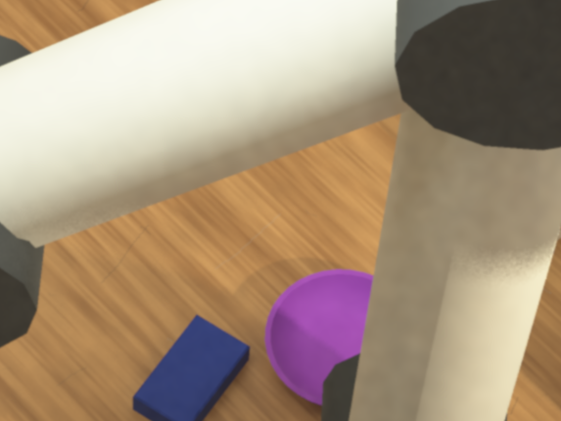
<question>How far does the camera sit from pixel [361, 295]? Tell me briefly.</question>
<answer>Close to 54.1 inches.</answer>
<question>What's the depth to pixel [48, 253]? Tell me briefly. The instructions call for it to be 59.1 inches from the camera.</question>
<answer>54.8 inches, roughly.</answer>
